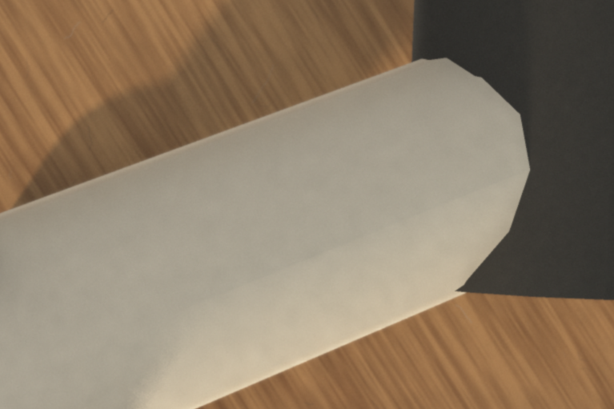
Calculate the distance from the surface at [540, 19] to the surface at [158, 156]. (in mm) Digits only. 121
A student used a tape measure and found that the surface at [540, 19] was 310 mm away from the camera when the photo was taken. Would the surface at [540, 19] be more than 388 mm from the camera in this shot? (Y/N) N
